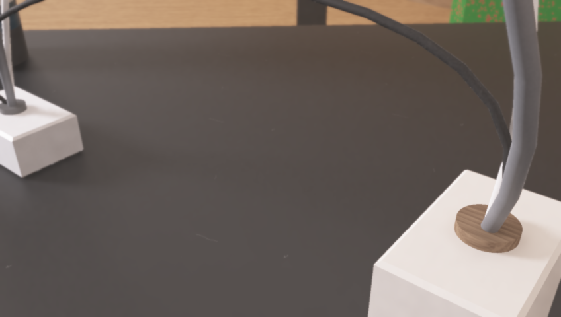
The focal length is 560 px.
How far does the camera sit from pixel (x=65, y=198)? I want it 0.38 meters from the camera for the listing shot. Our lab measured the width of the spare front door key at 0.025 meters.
0.414 meters.

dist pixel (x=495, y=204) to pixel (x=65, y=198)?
0.318 meters.

